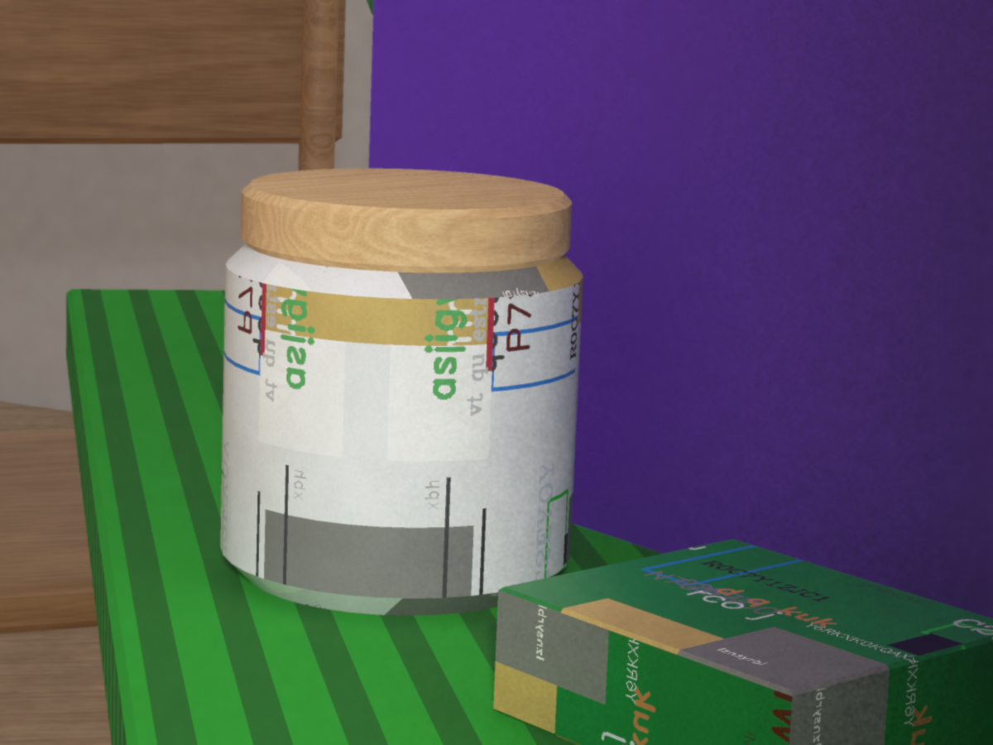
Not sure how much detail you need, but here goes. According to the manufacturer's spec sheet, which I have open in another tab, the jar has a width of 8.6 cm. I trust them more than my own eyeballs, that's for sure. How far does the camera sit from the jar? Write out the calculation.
Real size ~ 8.6 cm (given)
Edge pixels: (224, 386), (577, 398)
Size in pixels = sqrt((577 - 224)**2 + (398 - 386)**2) = 353 px
Focal length ~ 2500 px
Distance = focal length * real size / size in pixels = 2500 * 8.6 / 353 = 60.9 cm
